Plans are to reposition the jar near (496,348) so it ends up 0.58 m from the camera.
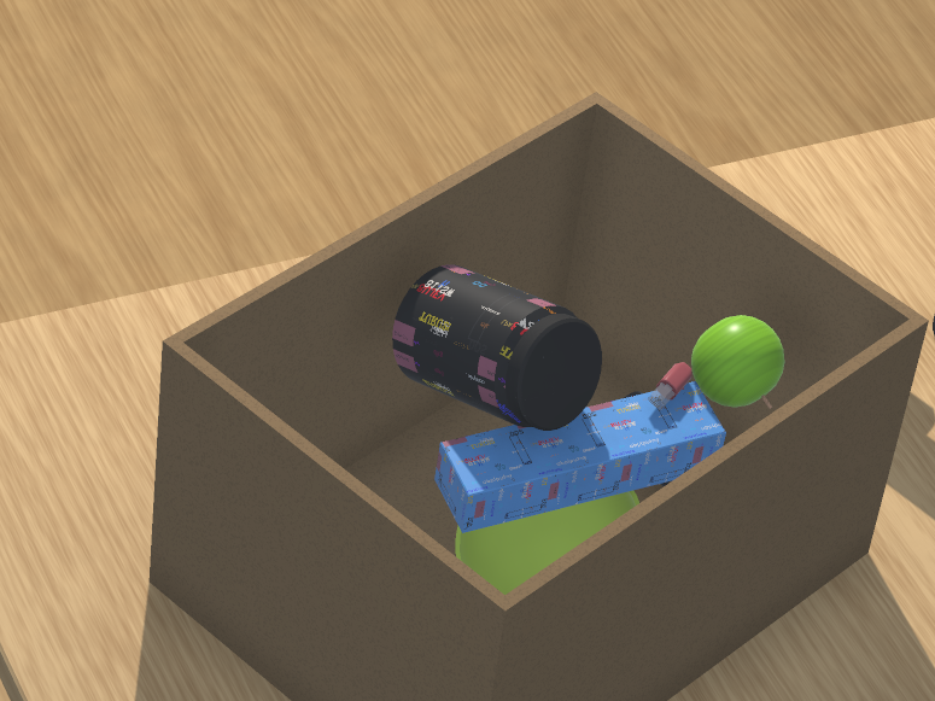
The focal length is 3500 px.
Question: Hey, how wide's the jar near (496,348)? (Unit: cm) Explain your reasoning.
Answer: Distance from the camera ≈ 227.7 cm
Edges: (474, 405), (520, 290)
Size in pixels = √((520 − 474)² + (405 − 290)²) = 124 px
True size = distance from the camera × size in pixels / focal length = 227.7 × 124 / 3500 = 8.1 cm
